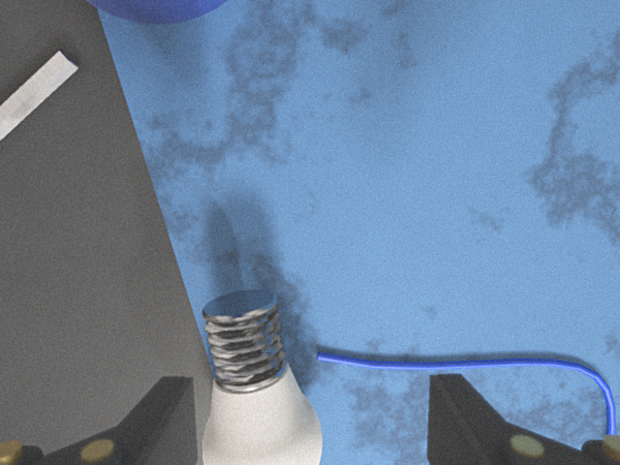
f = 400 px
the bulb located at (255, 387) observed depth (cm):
13
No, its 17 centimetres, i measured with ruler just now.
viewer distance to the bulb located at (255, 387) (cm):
17
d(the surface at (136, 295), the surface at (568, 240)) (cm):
23
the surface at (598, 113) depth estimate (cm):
20
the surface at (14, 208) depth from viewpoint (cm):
20
